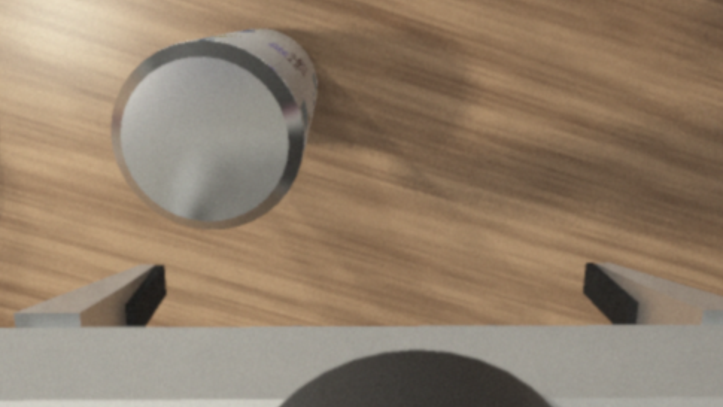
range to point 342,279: 32.3 cm.
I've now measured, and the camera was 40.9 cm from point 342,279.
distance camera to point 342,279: 40.9 cm.
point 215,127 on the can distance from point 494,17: 21.9 cm.
